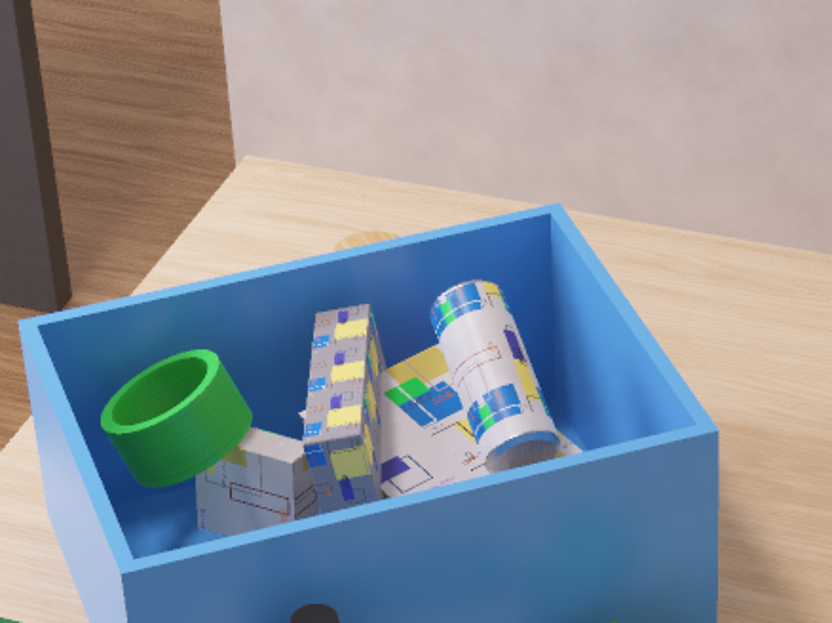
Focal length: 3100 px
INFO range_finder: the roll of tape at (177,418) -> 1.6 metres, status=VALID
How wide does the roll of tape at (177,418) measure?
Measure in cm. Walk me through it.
Distance ≈ 160.0 cm (your figure)
Edge pixels: (120, 455), (233, 382)
Size in the image = √((233 − 120)² + (455 − 382)²) = 135 px
True size = distance × size in the image ÷ focal length = 160.0 × 135 ÷ 3100 = 7.0 cm
